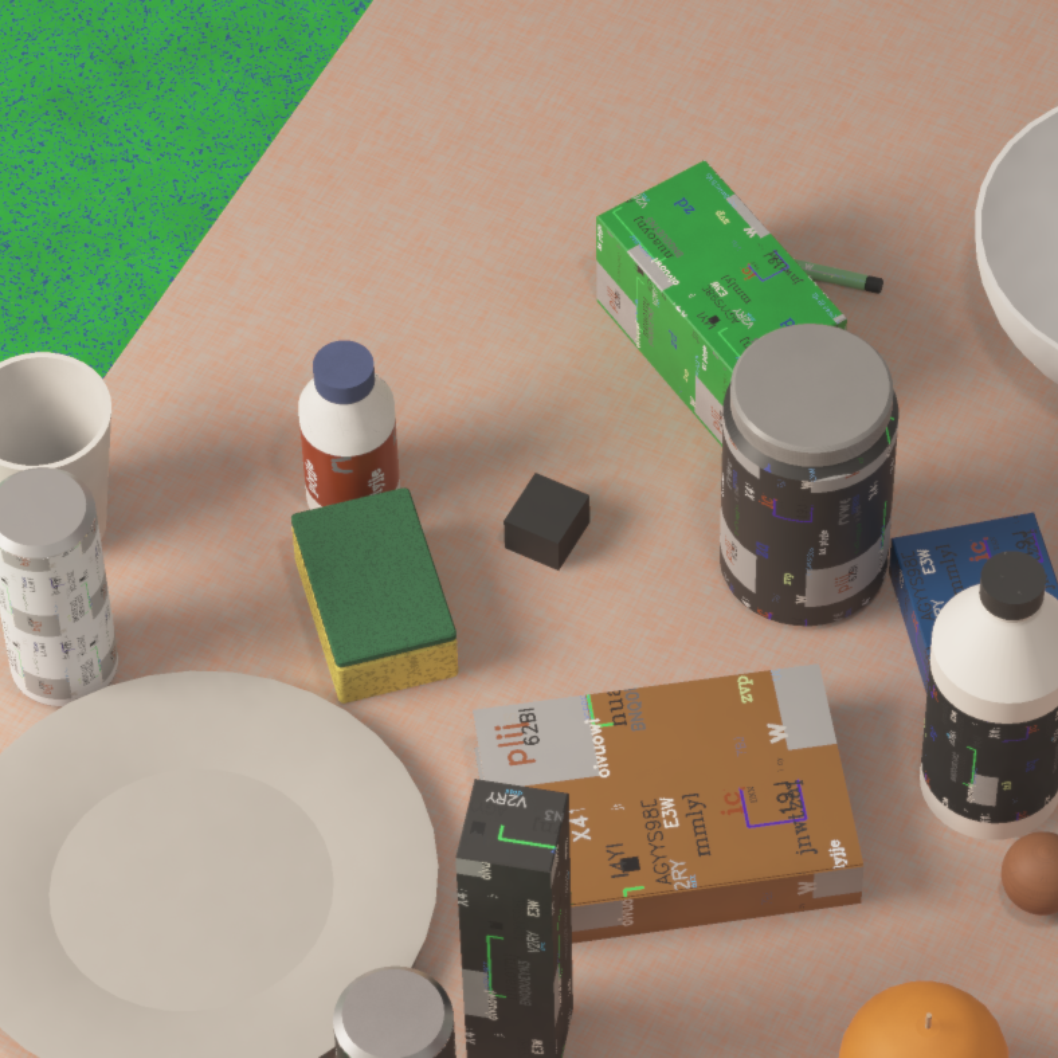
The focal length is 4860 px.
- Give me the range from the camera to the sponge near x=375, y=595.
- About 2.38 m.
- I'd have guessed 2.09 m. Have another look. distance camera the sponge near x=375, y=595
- About 2.38 m.
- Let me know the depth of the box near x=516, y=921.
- About 2.15 m.
